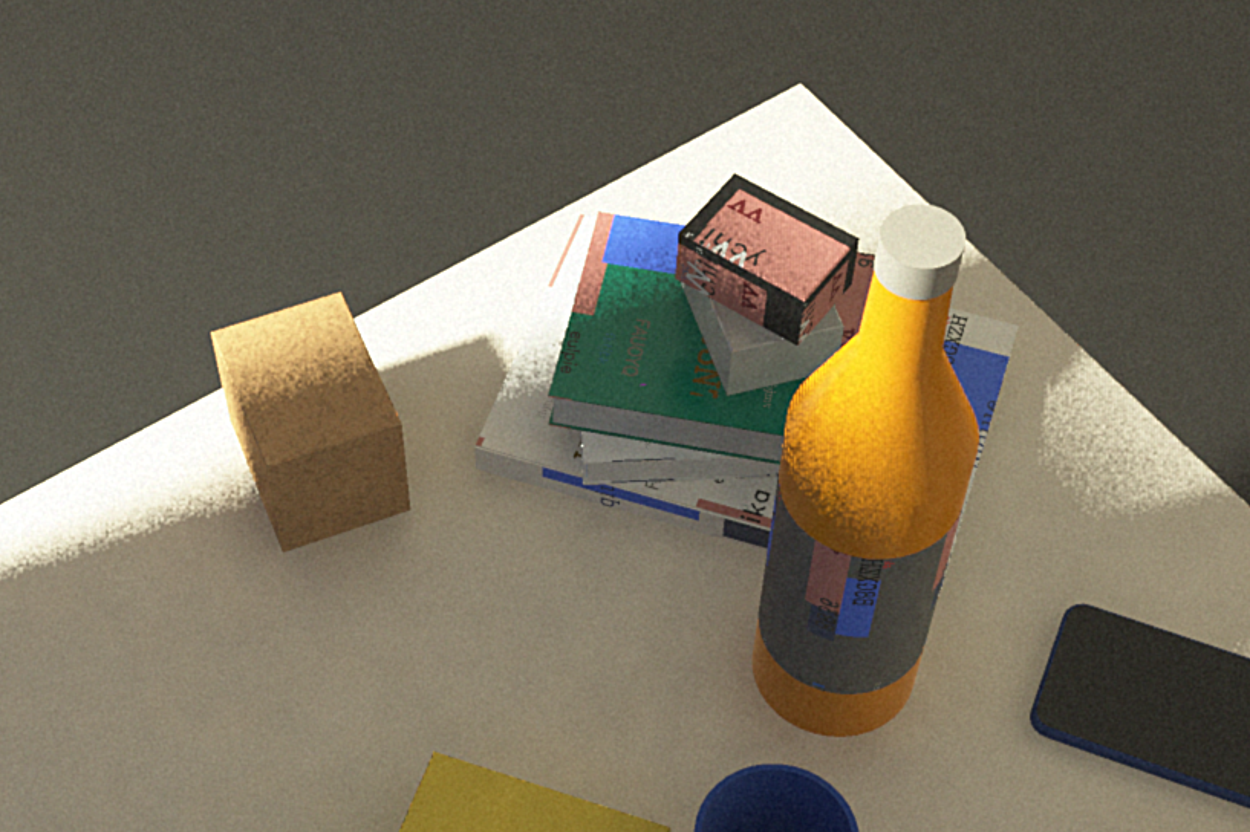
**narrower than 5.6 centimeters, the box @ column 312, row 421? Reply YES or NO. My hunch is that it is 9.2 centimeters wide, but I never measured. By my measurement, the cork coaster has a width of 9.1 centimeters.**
NO

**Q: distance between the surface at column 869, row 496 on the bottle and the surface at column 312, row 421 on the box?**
29 centimeters

